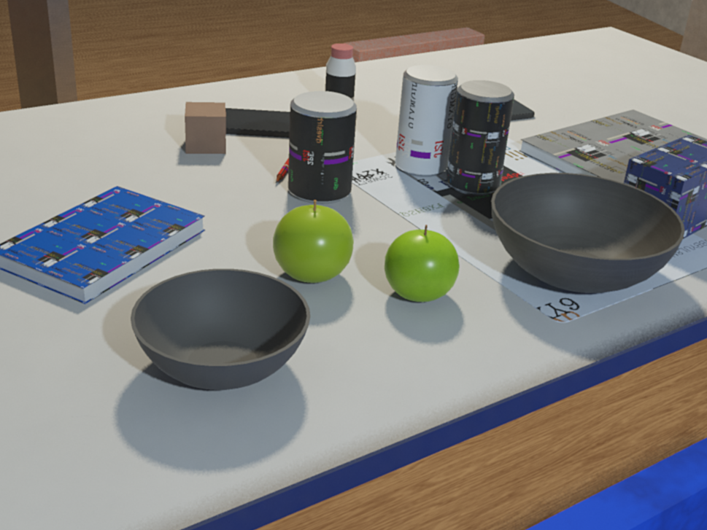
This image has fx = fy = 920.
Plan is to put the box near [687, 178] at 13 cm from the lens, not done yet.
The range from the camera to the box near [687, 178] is 97 cm.
